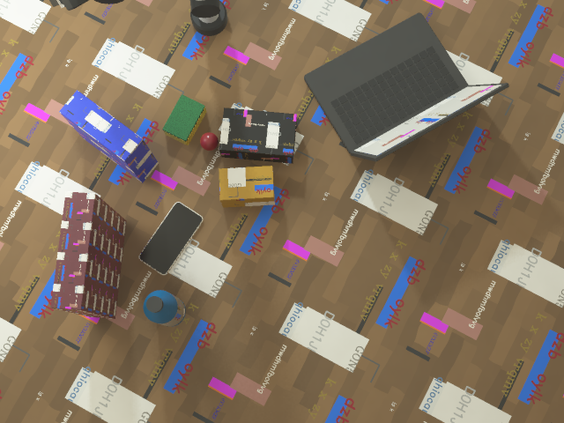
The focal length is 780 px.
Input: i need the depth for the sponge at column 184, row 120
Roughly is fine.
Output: 1.7 m.
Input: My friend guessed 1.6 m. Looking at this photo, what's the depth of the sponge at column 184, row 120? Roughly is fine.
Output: 1.7 m.
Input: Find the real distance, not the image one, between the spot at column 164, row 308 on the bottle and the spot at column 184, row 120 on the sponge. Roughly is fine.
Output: 0.4 m.
